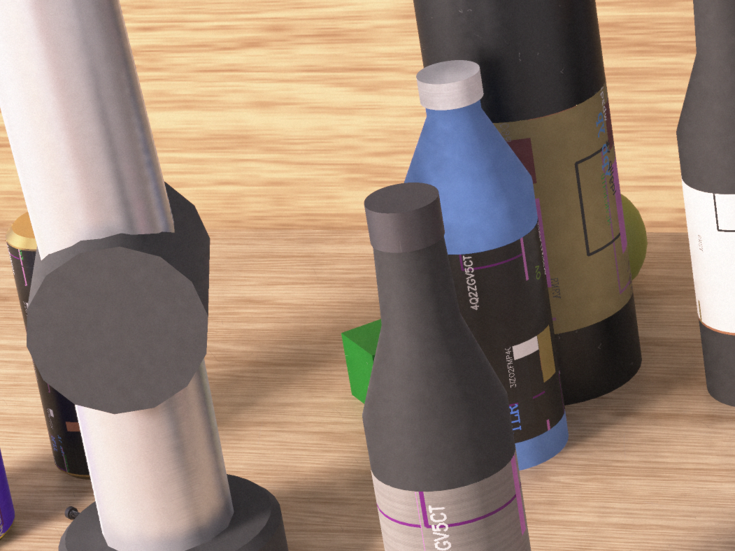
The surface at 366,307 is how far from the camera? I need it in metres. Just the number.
1.68
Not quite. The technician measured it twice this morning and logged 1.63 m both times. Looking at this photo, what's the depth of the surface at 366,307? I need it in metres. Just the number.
1.63
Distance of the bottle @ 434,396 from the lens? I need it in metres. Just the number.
1.18
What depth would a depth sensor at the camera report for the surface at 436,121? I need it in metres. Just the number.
1.39
